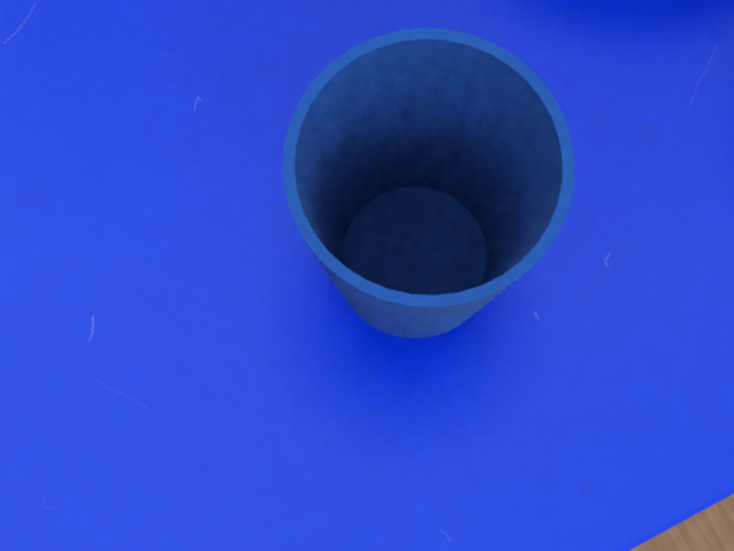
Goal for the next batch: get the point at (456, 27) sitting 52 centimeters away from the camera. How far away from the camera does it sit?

46.4 centimeters.

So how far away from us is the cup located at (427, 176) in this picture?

43.9 centimeters.

